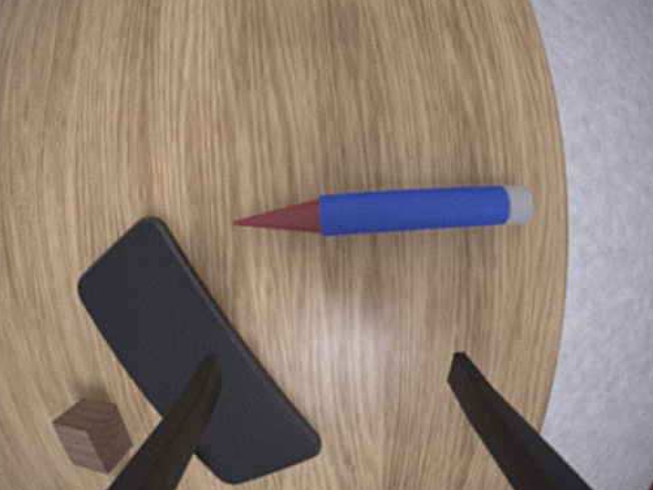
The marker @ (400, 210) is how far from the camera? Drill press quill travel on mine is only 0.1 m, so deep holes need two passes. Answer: 0.129 m
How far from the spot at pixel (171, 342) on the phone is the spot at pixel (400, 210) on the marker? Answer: 0.126 m
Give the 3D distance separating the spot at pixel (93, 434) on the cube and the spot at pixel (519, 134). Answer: 0.283 m
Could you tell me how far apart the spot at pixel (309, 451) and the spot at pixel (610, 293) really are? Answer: 1.526 m
